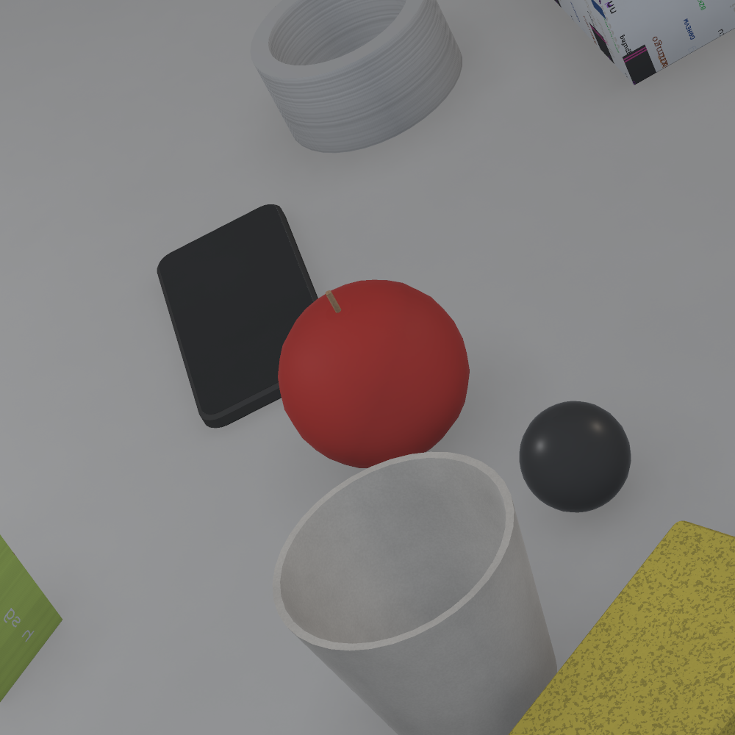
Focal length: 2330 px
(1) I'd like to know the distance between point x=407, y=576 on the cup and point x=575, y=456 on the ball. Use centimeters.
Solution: 7.7 cm
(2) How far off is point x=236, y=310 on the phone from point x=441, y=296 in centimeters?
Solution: 10.3 cm
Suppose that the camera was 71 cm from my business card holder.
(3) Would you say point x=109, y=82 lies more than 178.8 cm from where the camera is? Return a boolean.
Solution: False
